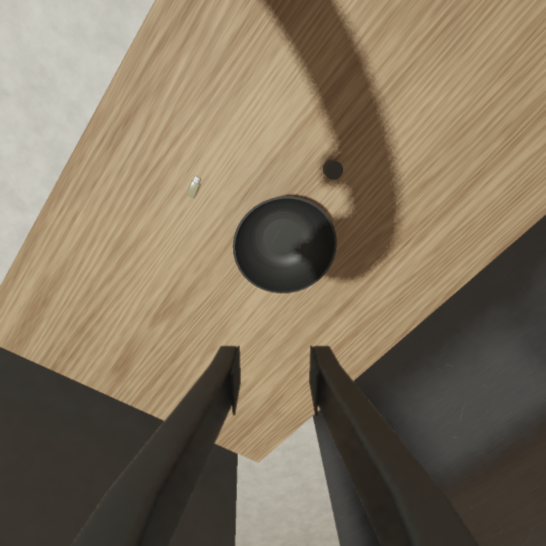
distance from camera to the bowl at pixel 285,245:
47.5 centimeters
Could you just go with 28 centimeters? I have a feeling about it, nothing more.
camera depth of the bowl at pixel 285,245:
47.5 centimeters
